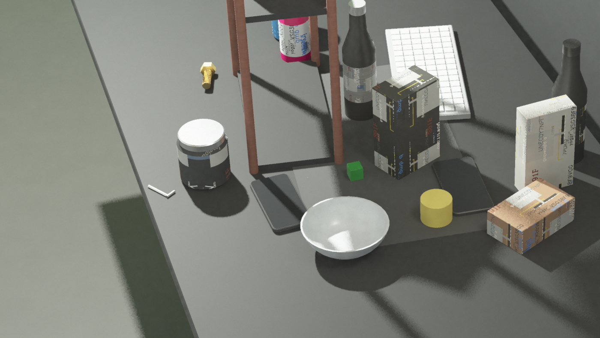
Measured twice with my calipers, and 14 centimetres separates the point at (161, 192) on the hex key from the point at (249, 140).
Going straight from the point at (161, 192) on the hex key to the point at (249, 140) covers 14 centimetres.
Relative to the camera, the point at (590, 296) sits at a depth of 214 centimetres.
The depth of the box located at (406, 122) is 231 centimetres.
